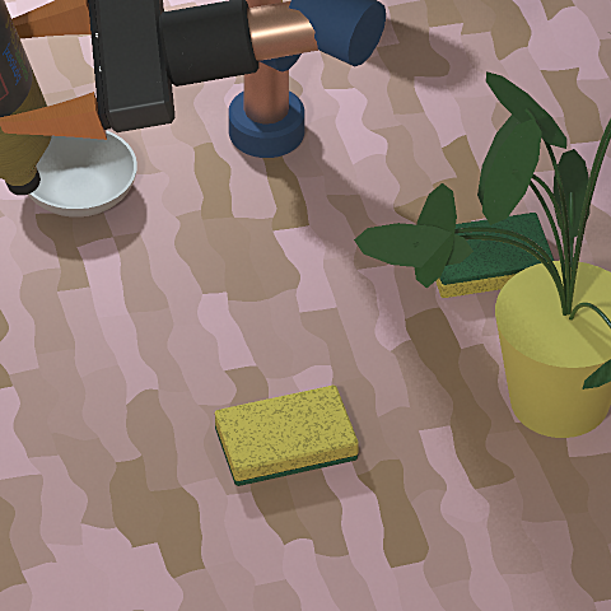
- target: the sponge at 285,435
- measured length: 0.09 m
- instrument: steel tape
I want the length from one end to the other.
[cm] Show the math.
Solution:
Physical size ≈ 9.0 cm (your figure)
So the length is 9.0 cm.
